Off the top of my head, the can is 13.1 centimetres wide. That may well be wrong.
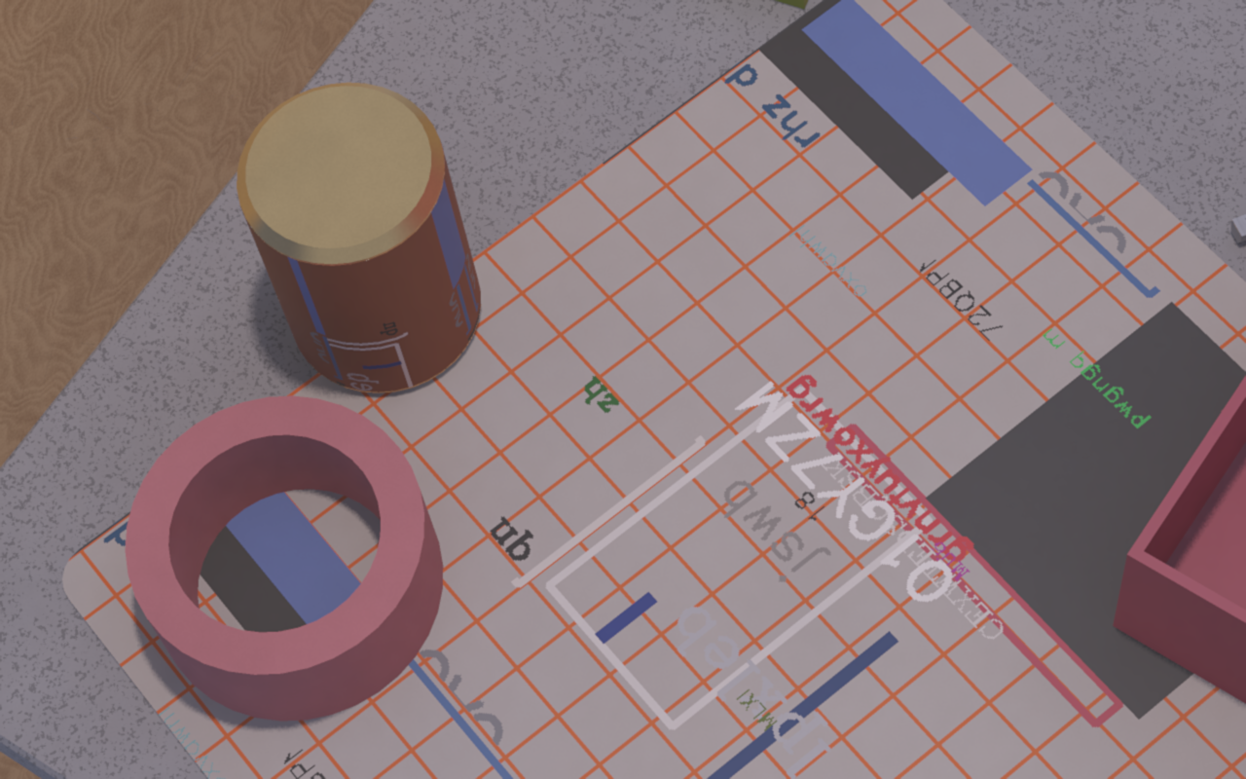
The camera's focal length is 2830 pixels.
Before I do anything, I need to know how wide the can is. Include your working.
Distance ≈ 100.7 cm
Edge pixels: (269, 275), (456, 200)
Apparent size = sqrt((456 - 269)^2 + (275 - 200)^2) = 201 px
True size = distance * apparent size / focal length = 100.7 * 201 / 2830 = 7.2 cm
